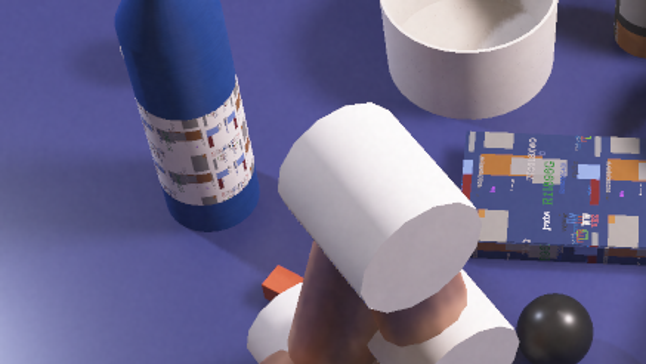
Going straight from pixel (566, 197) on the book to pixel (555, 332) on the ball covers 0.18 m.
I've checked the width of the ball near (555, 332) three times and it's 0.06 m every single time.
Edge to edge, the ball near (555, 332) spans 0.06 m.
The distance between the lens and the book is 1.35 m.
